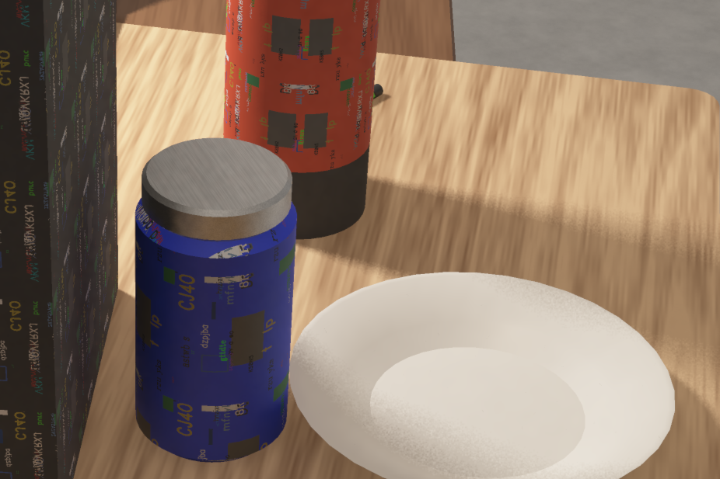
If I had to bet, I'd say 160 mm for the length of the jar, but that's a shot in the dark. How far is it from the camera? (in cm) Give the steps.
True size ≈ 14.1 cm
Edges: (215, 137), (215, 462)
Size in the image = 462 − 137 = 325 px
Focal length ≈ 2010 px
Distance from the camera = focal length × true size / size in the image = 2010 × 14.1 / 325 = 87.2 cm
